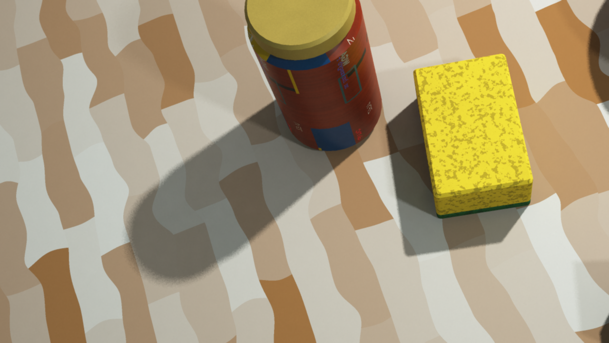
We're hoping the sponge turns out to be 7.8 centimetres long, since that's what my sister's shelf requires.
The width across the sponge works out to 6.1 centimetres.
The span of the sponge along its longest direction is 10 centimetres.
